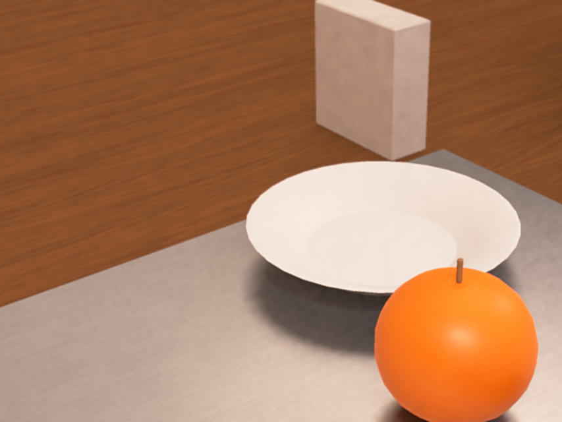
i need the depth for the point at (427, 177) Approximately 58.6cm.
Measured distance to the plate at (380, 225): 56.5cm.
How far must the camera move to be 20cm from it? Going by the figure you gave, it's 36.5cm.
